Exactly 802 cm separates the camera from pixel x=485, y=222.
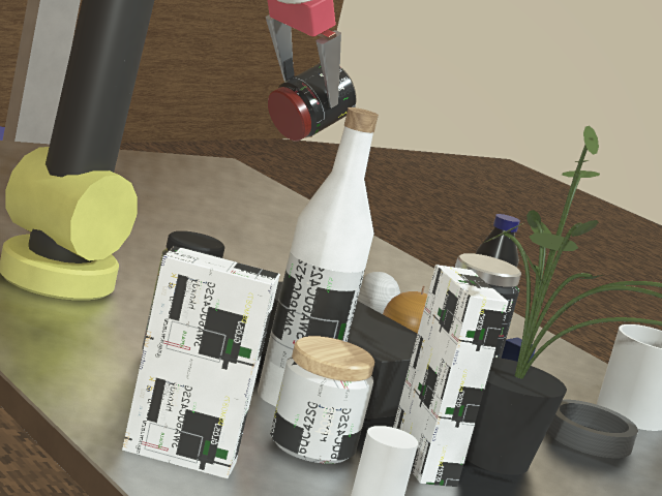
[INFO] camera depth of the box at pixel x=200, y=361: 163 cm.
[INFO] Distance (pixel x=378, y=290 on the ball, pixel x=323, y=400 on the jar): 63 cm.
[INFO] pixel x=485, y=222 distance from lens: 802 cm.
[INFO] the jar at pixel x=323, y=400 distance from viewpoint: 173 cm.
